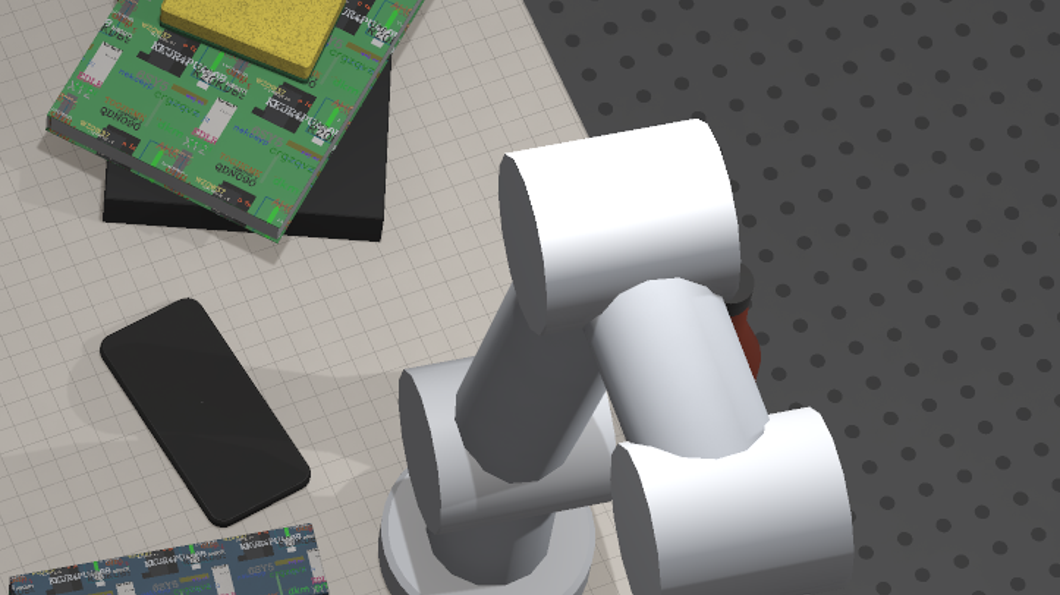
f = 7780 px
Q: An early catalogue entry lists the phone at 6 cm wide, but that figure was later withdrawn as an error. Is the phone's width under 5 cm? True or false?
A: false
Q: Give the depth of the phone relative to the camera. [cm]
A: approx. 485 cm
